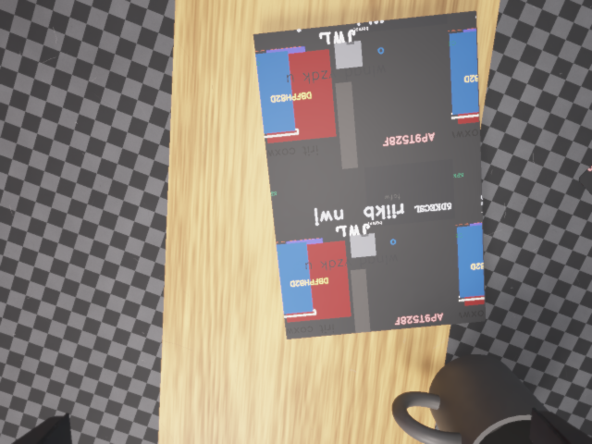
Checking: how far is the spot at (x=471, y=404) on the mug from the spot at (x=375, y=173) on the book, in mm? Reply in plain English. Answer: Approximately 157mm.
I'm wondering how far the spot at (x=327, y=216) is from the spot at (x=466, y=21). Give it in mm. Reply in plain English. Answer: Close to 148mm.
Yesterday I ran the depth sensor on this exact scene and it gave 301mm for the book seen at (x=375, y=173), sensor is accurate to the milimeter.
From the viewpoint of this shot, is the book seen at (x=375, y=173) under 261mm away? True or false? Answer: false
